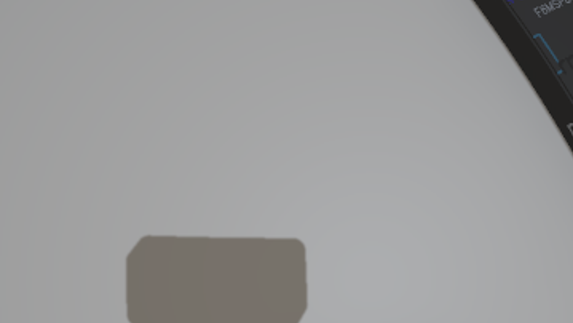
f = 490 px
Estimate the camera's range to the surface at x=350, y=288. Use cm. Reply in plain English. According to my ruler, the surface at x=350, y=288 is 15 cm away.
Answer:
From what you told me, 15 cm.
